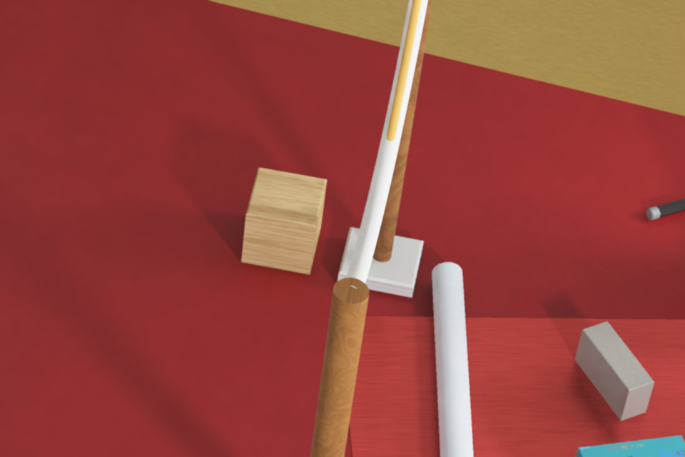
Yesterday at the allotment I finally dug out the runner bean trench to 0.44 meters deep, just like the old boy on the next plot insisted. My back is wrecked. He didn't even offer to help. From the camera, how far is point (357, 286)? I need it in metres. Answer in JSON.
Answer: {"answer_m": 1.5}
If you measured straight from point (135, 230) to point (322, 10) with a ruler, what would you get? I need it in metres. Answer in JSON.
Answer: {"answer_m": 1.69}
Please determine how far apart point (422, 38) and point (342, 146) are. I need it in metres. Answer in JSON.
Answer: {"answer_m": 0.3}
